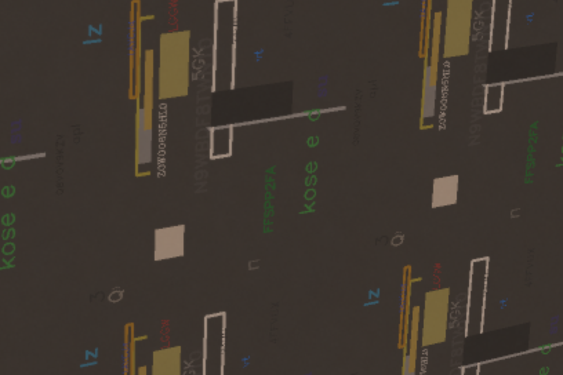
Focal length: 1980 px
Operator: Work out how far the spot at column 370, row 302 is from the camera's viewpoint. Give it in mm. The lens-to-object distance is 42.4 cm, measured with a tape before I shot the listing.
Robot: 424
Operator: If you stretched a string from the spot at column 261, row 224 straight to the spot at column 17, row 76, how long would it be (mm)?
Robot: 66
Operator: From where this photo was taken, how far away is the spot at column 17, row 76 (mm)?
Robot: 362
